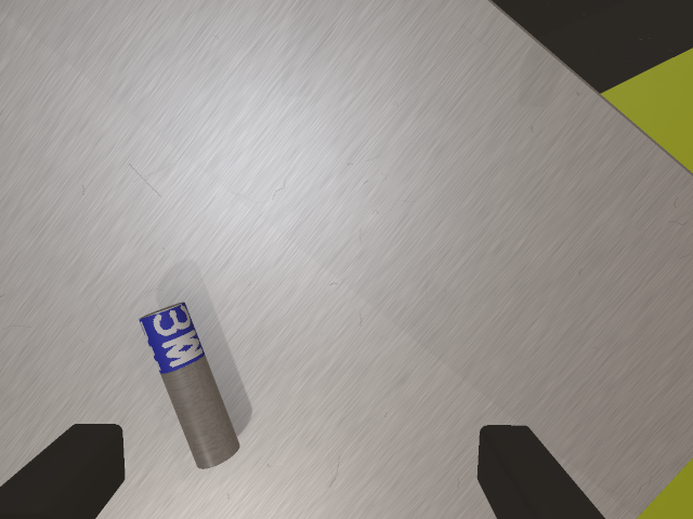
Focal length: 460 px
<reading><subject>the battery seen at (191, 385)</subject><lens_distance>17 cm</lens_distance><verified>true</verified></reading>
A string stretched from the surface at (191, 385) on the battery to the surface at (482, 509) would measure 13.1 cm.
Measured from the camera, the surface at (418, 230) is 18.1 cm away.
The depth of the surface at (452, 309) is 18.4 cm.
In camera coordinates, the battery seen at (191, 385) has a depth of 17 cm.
